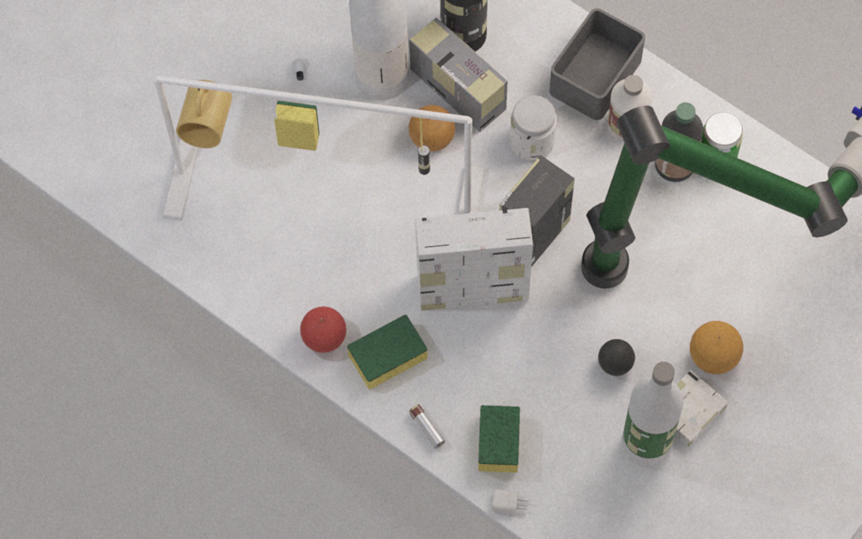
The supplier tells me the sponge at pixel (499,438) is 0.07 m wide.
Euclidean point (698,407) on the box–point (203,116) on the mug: 1.03 m
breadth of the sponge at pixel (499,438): 0.07 m
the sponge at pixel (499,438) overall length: 0.12 m
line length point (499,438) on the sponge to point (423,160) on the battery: 0.52 m
